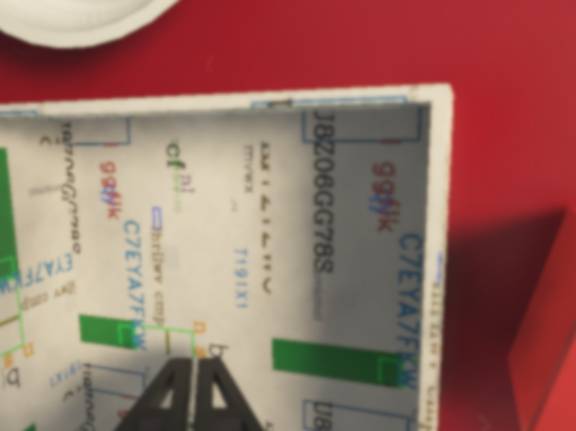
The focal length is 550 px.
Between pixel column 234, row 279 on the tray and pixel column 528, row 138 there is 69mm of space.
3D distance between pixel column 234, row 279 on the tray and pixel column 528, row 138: 69mm.
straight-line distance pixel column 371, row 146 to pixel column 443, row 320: 41mm.
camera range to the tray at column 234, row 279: 130mm.
